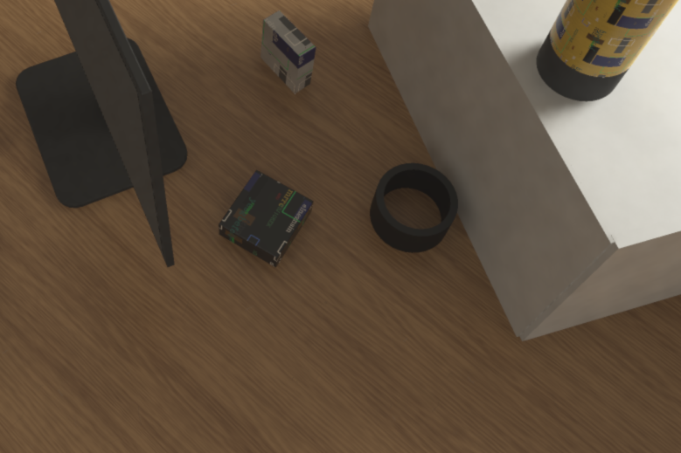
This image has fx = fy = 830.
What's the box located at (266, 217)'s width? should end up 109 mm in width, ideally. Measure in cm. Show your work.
Depth: about 95.9 cm
Edges: (236, 199), (295, 235)
Span in pixels = sqrt((295 - 236)^2 + (235 - 199)^2) = 69 px
Real span = depth * span in pixels / focal length = 95.9 * 69 / 830 = 8.0 cm
